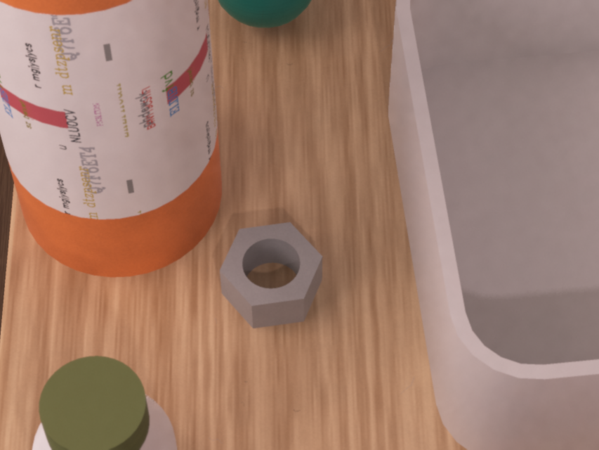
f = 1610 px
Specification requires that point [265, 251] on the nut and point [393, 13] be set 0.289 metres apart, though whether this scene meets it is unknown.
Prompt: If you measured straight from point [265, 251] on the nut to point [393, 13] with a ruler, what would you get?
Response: 0.129 metres

